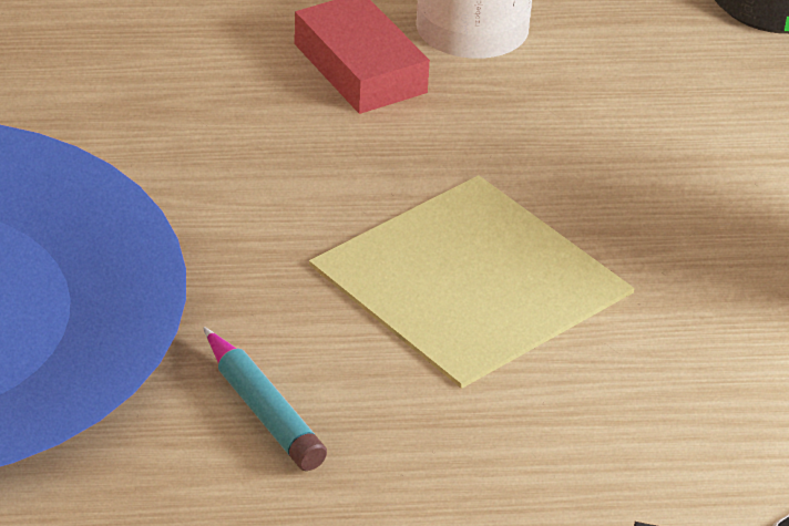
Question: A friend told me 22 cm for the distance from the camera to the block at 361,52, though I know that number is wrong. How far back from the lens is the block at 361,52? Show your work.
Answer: Real size ≈ 4.6 cm
Edge pixels: (330, 81), (391, 22)
Size in pixels = sqrt((391 - 330)^2 + (81 - 22)^2) = 85 px
Focal length ≈ 2420 px
Distance = focal length * real size / size in pixels = 2420 * 4.6 / 85 = 131.0 cm
